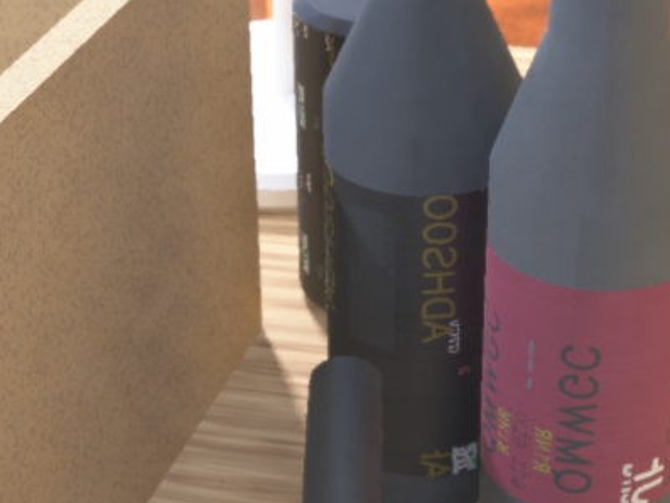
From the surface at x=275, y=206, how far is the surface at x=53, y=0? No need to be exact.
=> 0.16 meters
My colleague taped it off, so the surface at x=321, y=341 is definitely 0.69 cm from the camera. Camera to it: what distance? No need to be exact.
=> It looks closer to 0.69 meters, so I'd double-check that 0.69 cm.
